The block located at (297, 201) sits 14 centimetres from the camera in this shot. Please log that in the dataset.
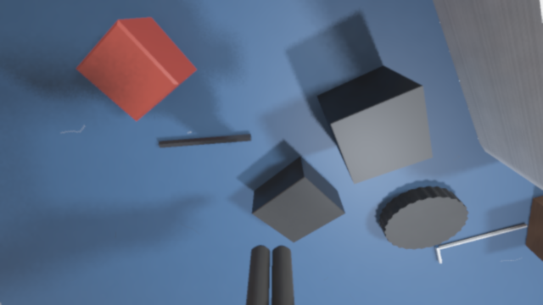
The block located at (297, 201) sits 14 centimetres from the camera.
